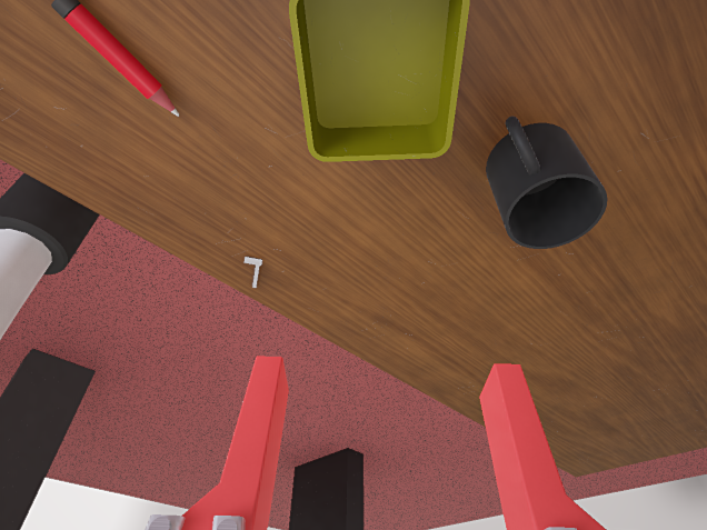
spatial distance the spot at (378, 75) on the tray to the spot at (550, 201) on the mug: 8 in.
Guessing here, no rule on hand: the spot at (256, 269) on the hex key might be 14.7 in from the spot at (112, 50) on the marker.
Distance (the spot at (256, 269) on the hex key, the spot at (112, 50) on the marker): 10.1 in.
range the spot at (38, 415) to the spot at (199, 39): 92.7 in.
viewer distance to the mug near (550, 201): 16.1 in.
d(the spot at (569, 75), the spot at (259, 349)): 78.3 in.
